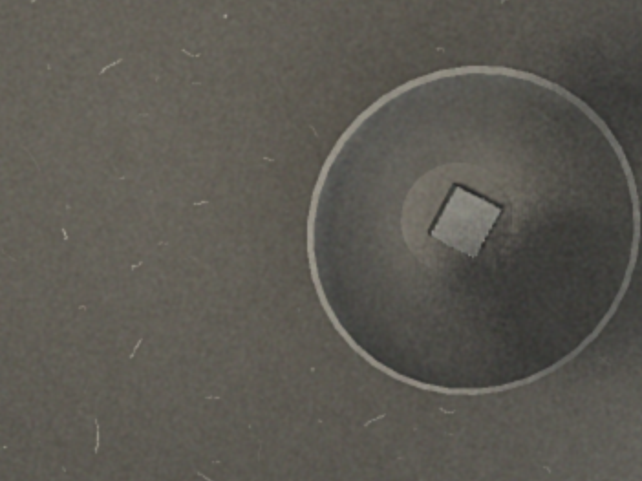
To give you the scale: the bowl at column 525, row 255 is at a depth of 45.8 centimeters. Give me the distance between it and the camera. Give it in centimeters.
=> 45.8 centimeters
